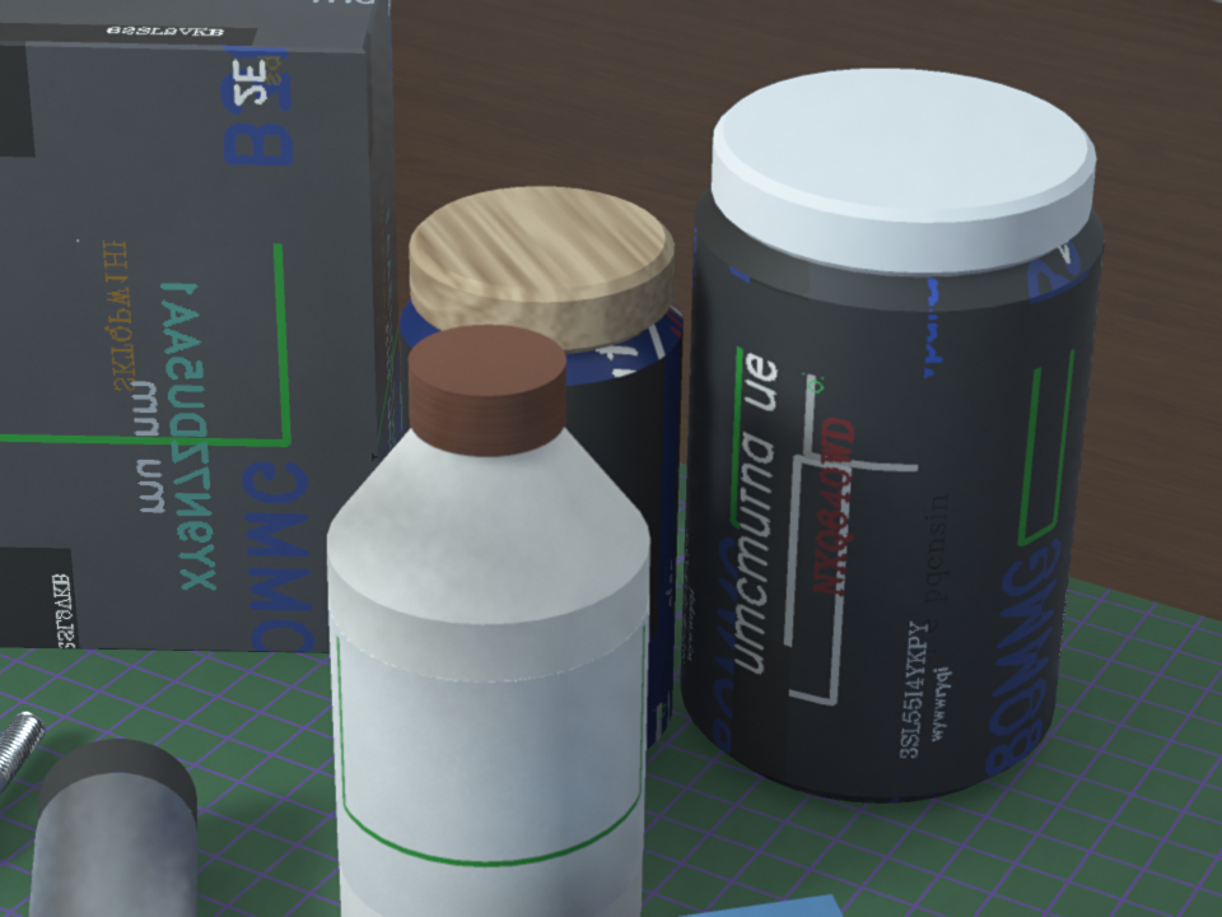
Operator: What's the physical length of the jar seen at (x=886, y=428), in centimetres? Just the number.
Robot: 16.2
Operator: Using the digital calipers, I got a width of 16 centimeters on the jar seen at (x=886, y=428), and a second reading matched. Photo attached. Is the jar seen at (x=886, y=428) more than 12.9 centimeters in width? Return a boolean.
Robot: True
